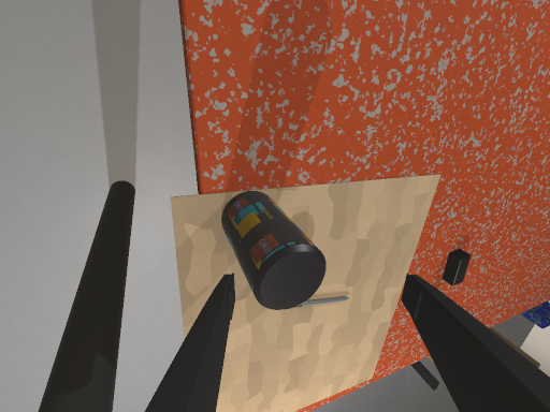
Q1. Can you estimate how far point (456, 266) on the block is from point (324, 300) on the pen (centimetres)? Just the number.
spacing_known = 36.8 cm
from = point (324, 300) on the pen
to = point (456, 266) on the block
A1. 36.8

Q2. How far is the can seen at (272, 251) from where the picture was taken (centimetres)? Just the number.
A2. 27.1

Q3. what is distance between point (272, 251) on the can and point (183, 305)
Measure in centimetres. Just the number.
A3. 24.9

